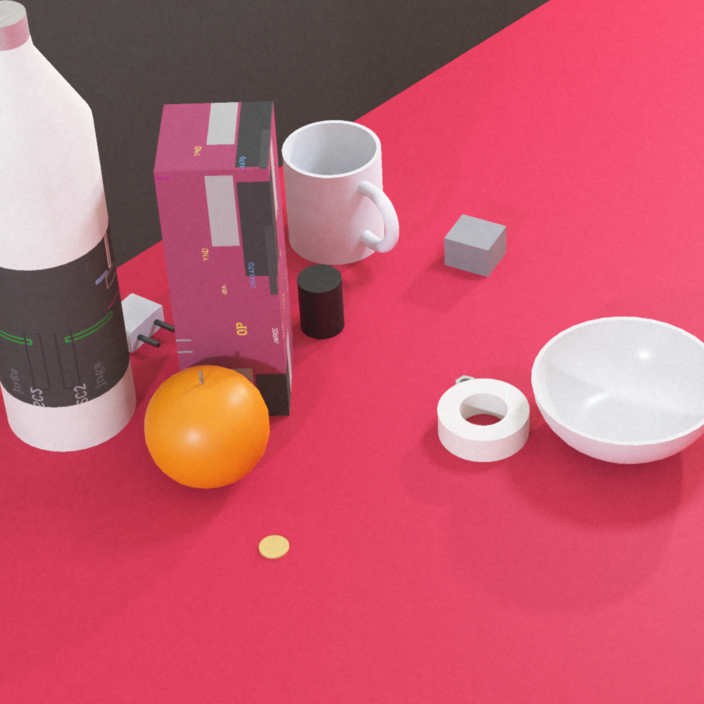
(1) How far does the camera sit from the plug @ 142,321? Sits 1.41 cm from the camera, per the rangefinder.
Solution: 1.41 cm can't be right. It looks like about 1.41 metres.
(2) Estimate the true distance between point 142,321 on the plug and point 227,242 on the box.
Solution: 0.17 metres or so.
